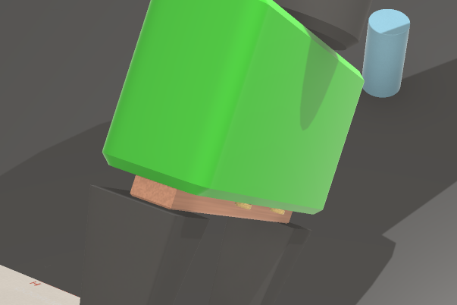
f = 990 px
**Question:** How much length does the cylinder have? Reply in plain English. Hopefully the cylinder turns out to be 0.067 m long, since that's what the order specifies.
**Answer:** 0.058 m or so.

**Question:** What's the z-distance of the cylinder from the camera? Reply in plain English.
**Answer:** The camera is 0.621 m from the cylinder.

